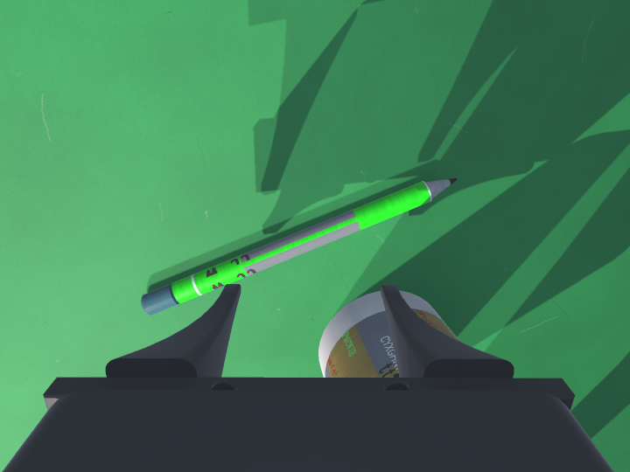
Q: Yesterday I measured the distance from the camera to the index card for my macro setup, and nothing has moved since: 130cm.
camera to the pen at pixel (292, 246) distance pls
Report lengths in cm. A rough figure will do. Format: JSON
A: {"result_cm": 16}
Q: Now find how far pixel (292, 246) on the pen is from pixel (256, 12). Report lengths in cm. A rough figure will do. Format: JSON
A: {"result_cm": 8}
